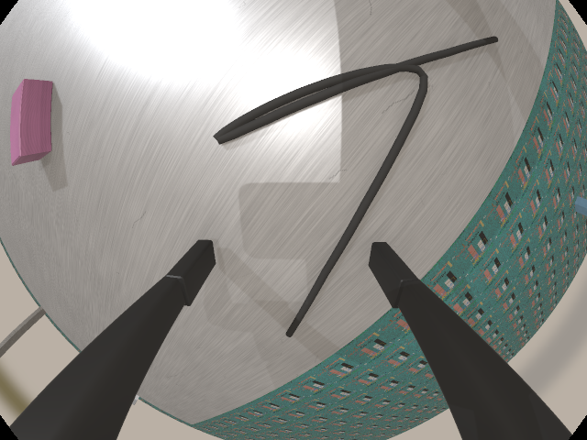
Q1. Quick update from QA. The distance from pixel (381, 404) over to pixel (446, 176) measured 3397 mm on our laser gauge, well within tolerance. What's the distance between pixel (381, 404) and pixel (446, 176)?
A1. 3397 mm

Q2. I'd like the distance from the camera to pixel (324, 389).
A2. 1884 mm

